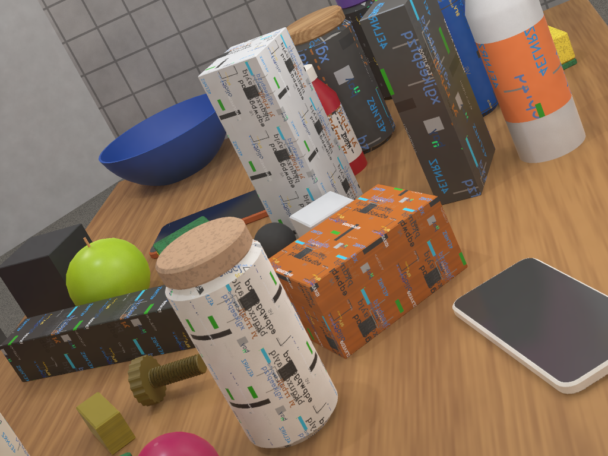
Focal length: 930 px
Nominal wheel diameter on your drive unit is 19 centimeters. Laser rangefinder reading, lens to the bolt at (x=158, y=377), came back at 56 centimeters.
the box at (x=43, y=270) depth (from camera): 73.9 centimeters.
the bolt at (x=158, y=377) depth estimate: 56 centimeters.
